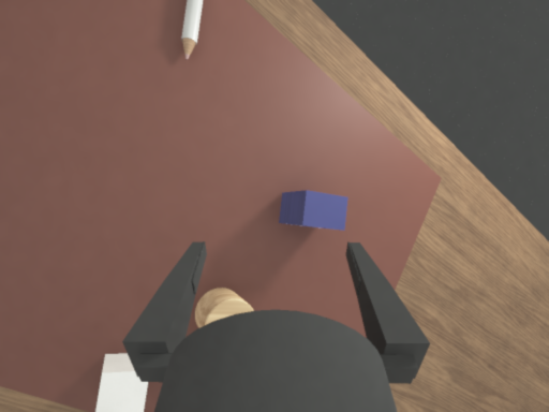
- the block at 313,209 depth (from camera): 10.8 in.
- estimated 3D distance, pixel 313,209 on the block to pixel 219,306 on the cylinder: 4.3 in.
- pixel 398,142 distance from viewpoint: 14.9 in.
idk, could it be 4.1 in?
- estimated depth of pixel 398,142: 14.9 in.
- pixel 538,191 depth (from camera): 68.4 in.
